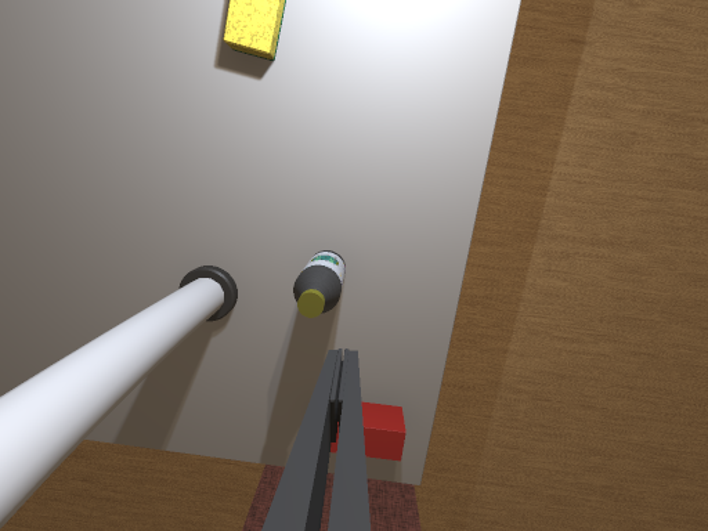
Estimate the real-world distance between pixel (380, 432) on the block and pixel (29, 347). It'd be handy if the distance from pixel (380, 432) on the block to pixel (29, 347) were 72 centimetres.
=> About 62.1 centimetres, straight-line.
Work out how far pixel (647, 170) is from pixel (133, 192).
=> Around 172.7 centimetres, point to point.
